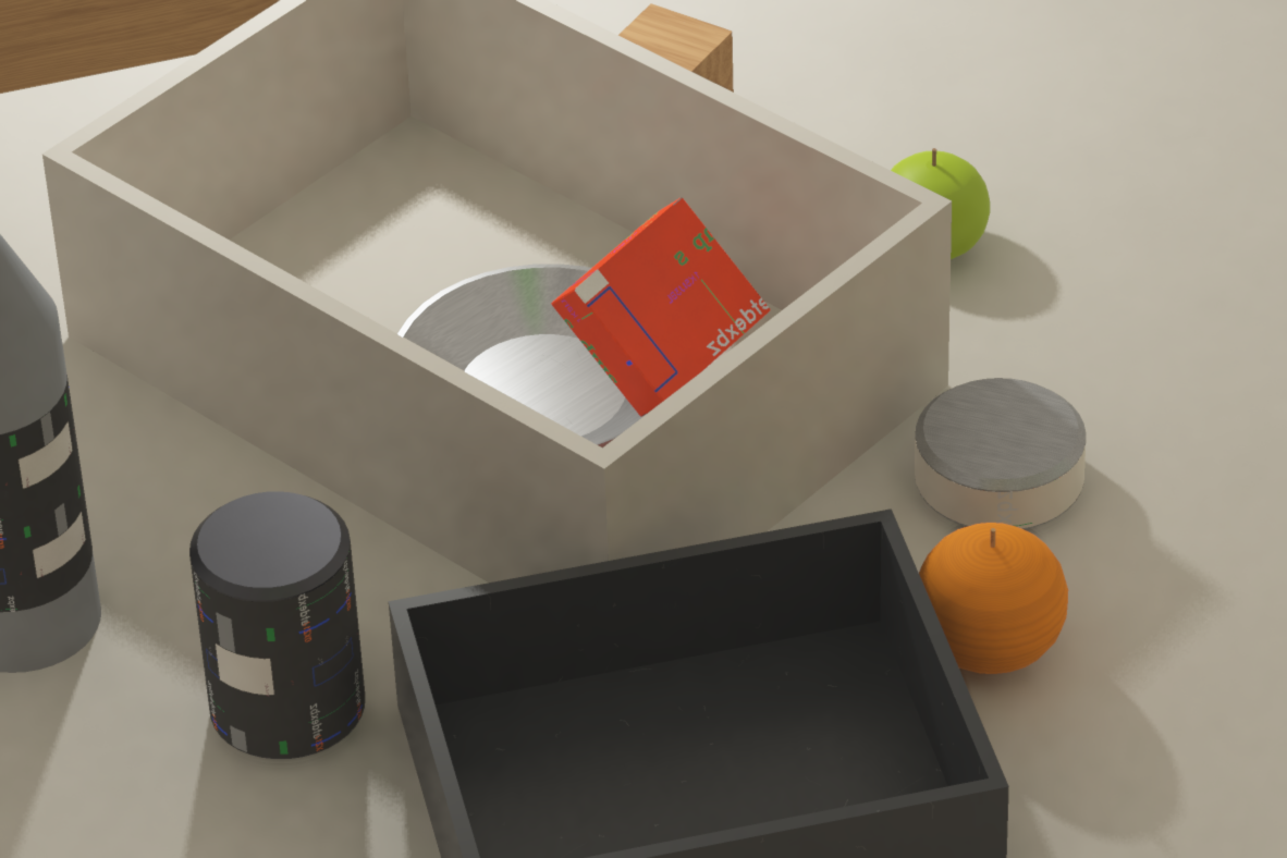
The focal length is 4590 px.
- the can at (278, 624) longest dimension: 0.13m
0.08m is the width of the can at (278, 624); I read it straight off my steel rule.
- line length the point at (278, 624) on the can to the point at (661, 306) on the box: 0.33m
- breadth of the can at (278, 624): 0.08m
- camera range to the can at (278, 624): 2.29m
